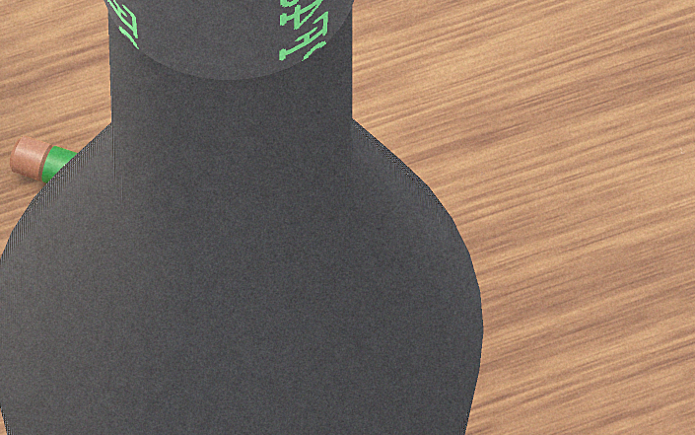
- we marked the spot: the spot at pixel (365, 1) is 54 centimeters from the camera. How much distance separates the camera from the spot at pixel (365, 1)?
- 54 centimeters
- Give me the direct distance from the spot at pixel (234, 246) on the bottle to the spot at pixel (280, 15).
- 4.8 centimeters
